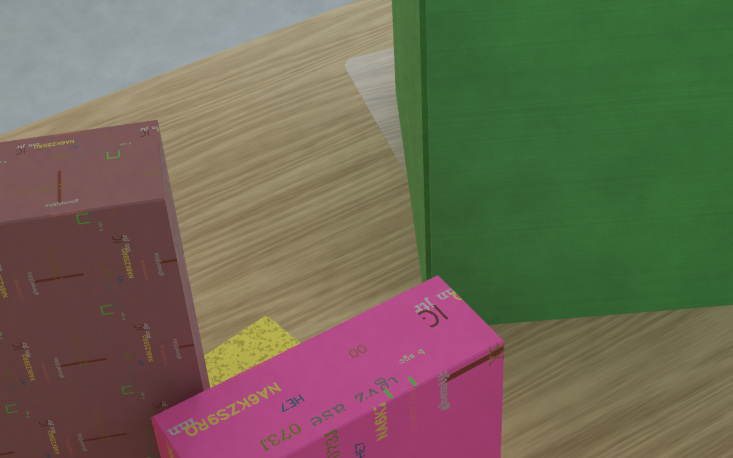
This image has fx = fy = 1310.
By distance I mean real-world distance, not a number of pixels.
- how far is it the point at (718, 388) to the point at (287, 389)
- 0.361 m
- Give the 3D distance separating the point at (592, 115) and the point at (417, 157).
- roughly 0.132 m
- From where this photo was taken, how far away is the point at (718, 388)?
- Roughly 0.856 m from the viewpoint.
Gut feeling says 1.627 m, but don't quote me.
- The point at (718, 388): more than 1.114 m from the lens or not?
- No
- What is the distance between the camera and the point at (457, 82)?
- Close to 0.768 m.
